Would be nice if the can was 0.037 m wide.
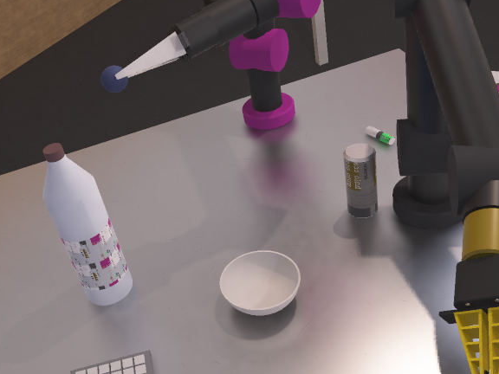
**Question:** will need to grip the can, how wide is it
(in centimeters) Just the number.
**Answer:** 5

